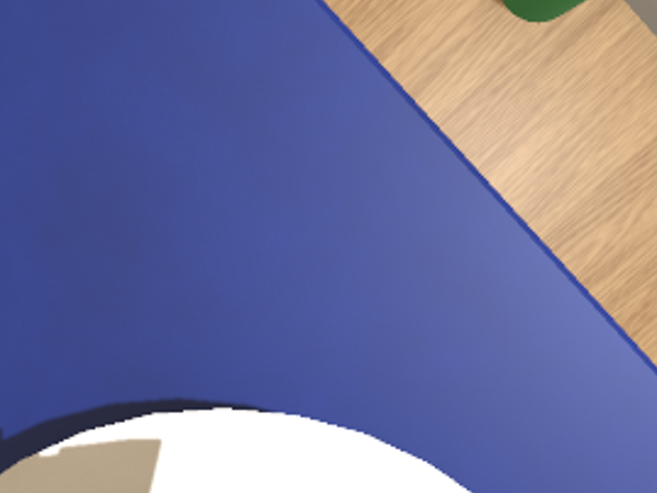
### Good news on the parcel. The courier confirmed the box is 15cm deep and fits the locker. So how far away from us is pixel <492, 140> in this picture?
around 114.3cm

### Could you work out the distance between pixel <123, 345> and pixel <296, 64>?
around 9.3cm

